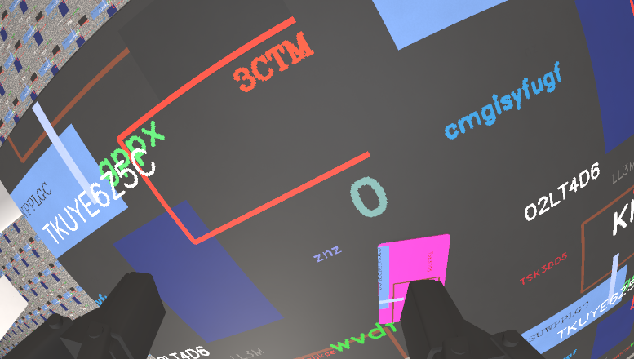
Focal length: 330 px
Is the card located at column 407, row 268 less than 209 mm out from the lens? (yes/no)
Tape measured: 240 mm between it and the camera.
no

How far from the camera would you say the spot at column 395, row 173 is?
around 209 mm

